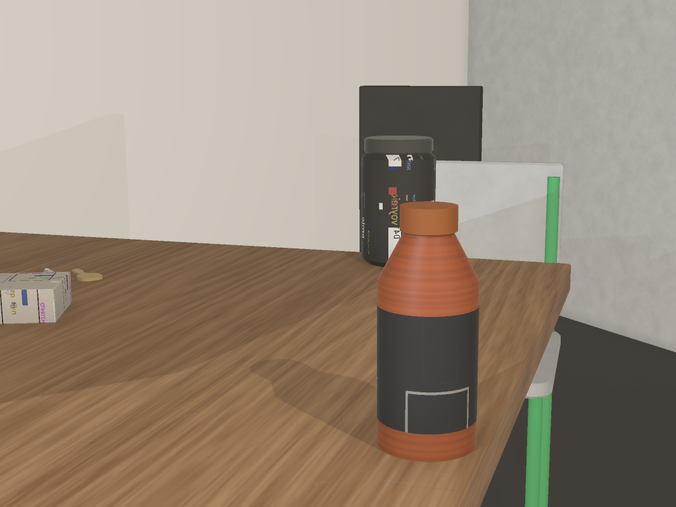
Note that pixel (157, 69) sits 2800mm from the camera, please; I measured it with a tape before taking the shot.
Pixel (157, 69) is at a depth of 2800mm.
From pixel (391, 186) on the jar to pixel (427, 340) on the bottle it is 356mm.
